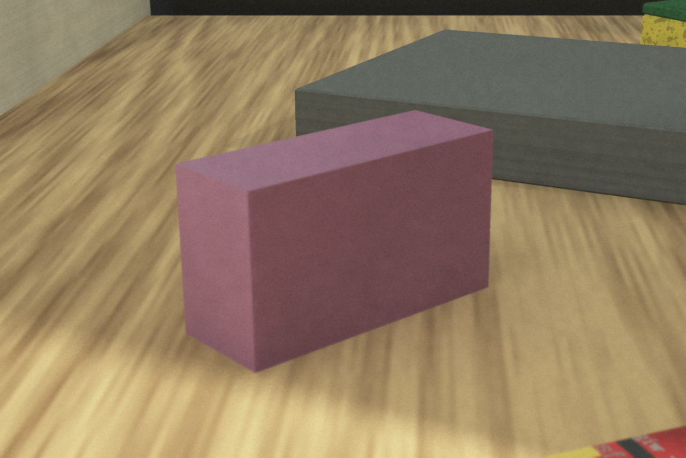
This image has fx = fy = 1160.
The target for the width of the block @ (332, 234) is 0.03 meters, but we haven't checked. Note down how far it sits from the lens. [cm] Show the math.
Physical span: about 5.7 cm
Edges: (317, 132), (362, 333)
Span in pixels = sqrt((362 - 317)^2 + (333 - 132)^2) = 206 px
Distance from the camera = focal length * physical span / span in pixels = 1160 * 5.7 / 206 = 32.1 cm
